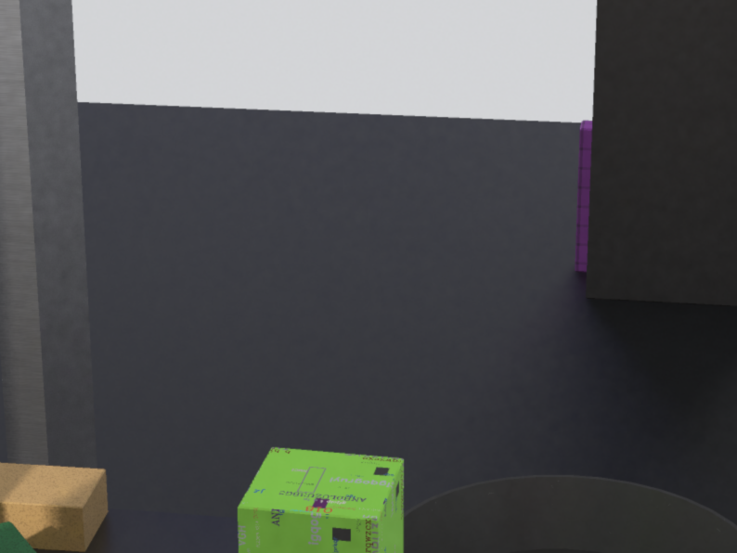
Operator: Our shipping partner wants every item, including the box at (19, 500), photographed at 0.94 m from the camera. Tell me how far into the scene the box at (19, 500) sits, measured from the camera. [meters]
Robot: 1.3 m.
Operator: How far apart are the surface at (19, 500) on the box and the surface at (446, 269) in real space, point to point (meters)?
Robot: 3.2 m.
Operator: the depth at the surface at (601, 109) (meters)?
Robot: 4.14 m.
